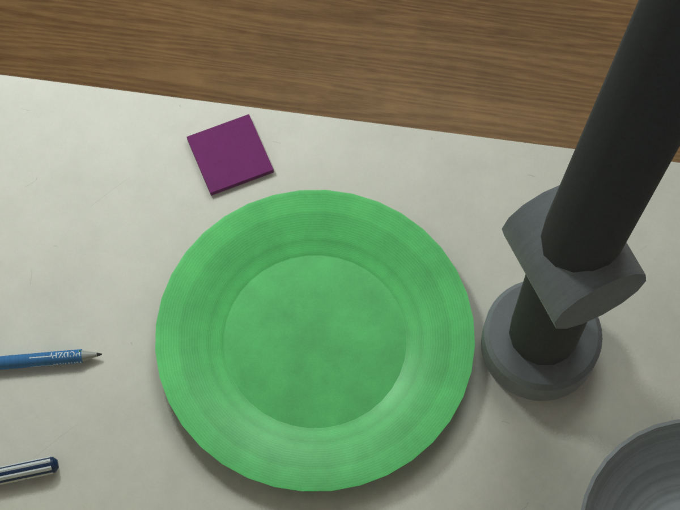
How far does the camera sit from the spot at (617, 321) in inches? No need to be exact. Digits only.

51

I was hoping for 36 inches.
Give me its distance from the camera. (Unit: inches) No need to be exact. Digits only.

51

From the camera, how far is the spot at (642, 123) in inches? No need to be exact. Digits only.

35

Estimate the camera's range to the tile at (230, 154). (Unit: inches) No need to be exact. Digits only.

53

